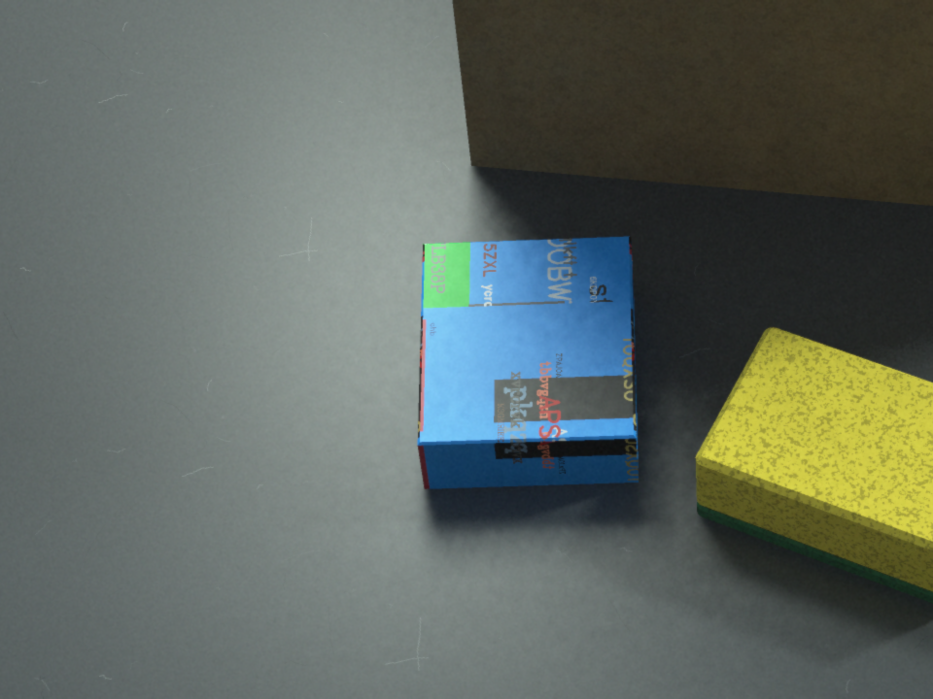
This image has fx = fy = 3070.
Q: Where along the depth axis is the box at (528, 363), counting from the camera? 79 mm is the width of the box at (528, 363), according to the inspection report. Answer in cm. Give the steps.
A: Real size = 7.9 cm (as stated)
Edges: (420, 366), (635, 359)
Apparent size = √((635 − 420)² + (366 − 359)²) = 215 px
Distance = focal length × real size / apparent size = 3070 × 7.9 / 215 = 112.8 cm
